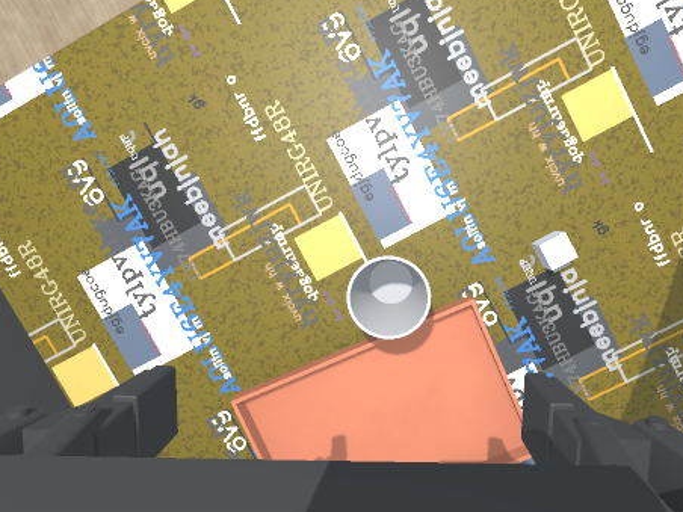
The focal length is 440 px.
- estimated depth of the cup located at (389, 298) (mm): 488
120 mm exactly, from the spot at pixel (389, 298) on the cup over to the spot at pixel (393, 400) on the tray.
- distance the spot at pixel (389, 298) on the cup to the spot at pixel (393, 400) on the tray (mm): 120
